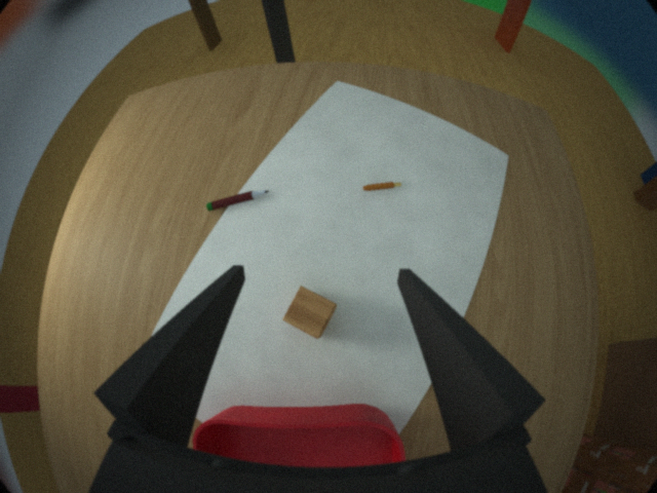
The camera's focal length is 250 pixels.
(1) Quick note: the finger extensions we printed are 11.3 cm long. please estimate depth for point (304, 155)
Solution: about 34.4 cm
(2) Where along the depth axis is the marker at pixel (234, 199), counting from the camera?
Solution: about 31.5 cm
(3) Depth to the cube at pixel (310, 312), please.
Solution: about 23.7 cm
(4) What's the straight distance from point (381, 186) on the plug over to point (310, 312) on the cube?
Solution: about 18.1 cm
